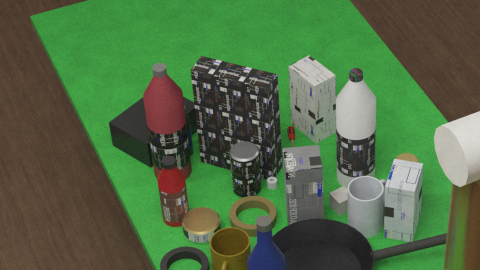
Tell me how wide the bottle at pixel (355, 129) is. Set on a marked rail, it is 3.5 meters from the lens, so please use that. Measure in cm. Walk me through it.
Depth = 350.0 cm (given)
Edges: (336, 128), (375, 128)
Span in the image = 375 - 336 = 39 px
Focal length: about 1300 px
Real span = depth * span in the image / focal length = 350.0 * 39 / 1300 = 10.5 cm
